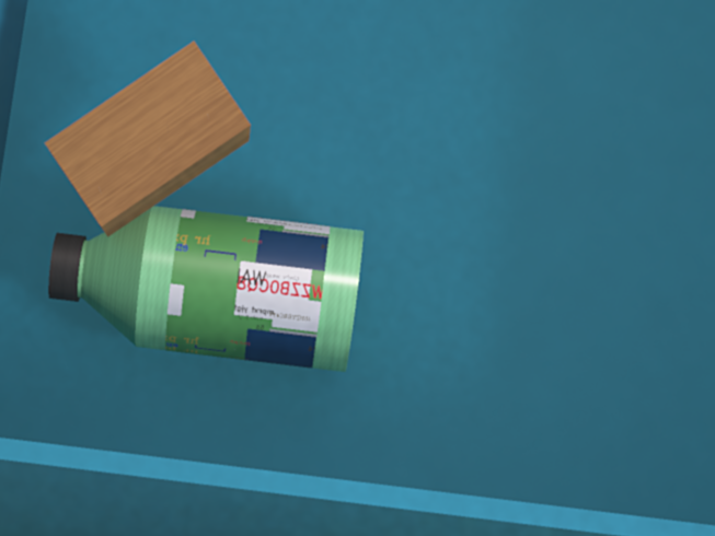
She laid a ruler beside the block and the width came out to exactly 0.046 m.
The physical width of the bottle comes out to 0.059 m.
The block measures 0.046 m across.
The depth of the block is 0.979 m.
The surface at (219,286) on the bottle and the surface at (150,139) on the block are 0.073 m apart.
